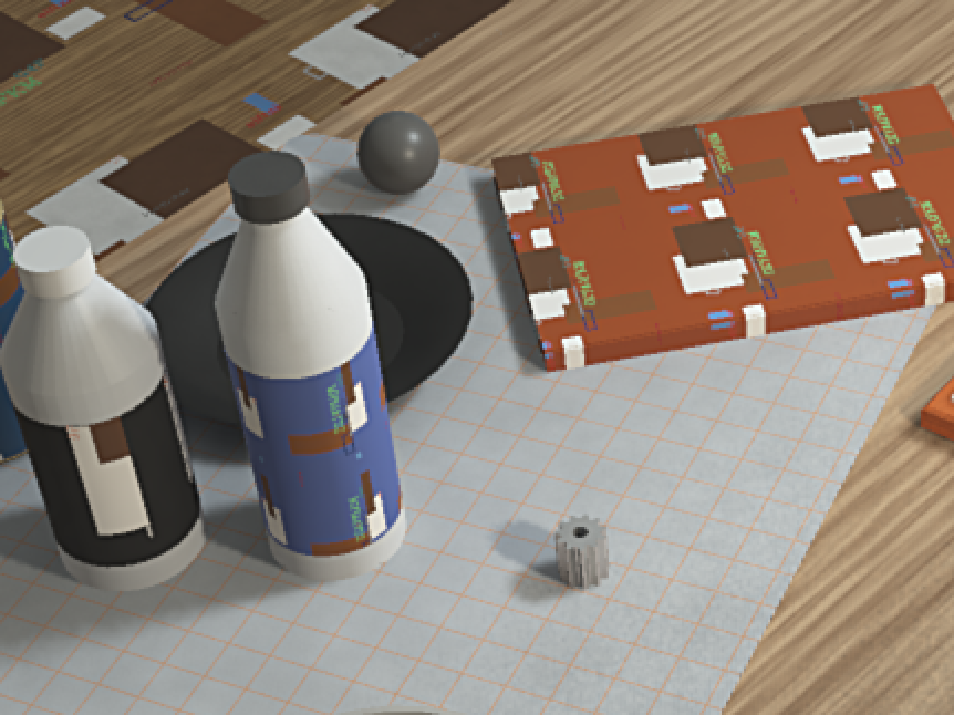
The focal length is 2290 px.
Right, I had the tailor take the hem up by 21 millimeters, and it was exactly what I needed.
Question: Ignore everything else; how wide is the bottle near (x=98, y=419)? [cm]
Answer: 6.3 cm

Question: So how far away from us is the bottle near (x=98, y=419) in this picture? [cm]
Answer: 92.9 cm

